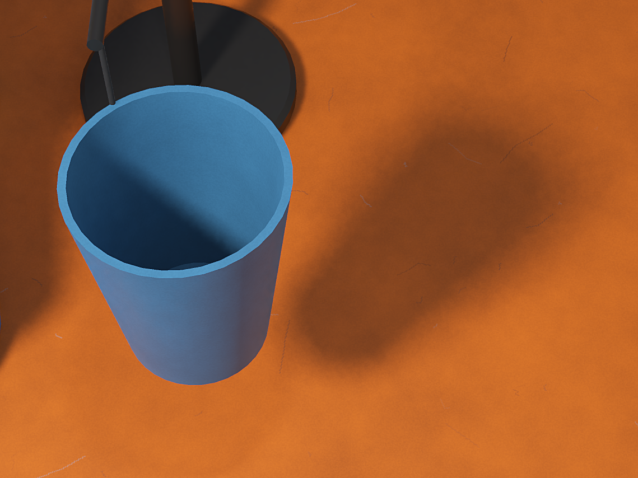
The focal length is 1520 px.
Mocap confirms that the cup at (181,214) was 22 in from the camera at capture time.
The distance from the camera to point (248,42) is 30.6 in.
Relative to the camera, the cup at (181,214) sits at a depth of 22 in.
